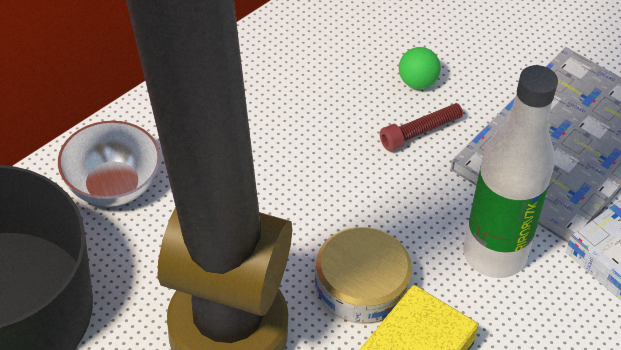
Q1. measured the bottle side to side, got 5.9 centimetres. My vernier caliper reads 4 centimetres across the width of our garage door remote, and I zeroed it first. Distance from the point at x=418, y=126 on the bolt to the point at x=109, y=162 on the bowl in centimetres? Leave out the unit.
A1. 30.4

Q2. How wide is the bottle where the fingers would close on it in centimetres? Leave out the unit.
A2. 5.9

